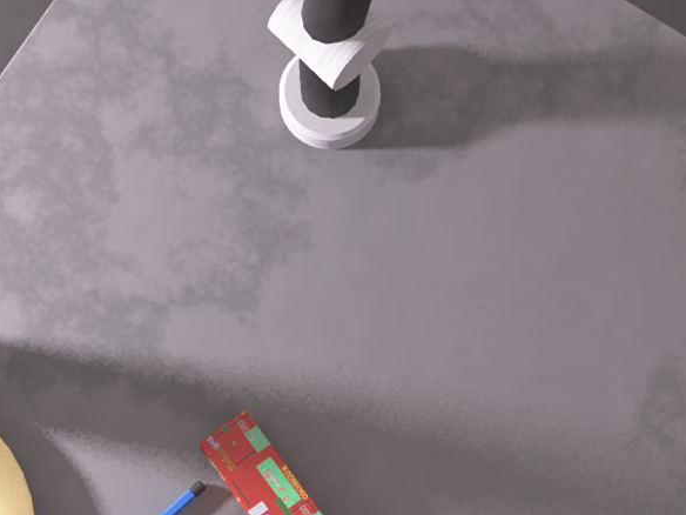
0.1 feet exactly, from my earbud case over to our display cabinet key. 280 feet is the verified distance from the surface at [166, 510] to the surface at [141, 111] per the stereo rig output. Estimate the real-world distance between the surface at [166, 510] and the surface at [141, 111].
That 280 feet doesn't fit this picture. I'd estimate 1.1 feet.
